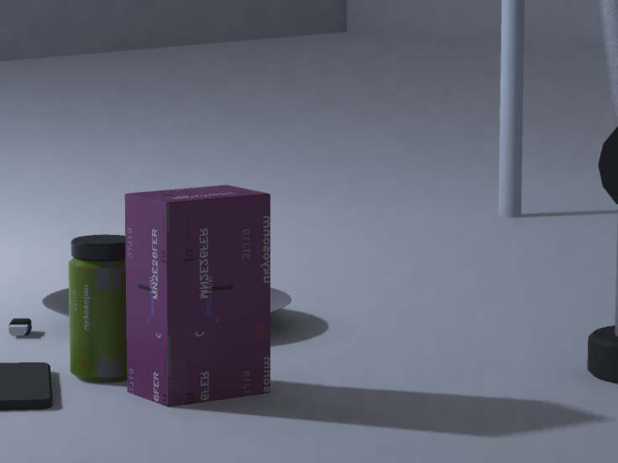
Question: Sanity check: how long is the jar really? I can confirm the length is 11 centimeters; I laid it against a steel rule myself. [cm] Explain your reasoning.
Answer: Physical size = 11.0 cm, as given
No estimate is needed, so the answer is 11.0 cm.
